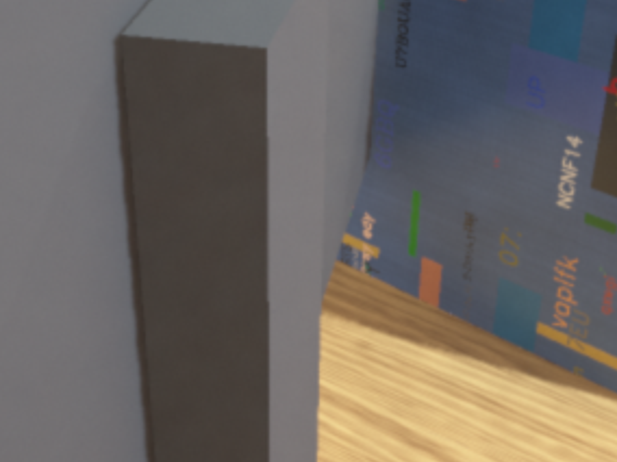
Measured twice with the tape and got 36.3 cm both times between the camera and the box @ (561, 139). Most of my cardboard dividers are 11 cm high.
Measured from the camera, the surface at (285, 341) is 17.1 cm away.
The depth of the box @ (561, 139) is 36.3 cm.
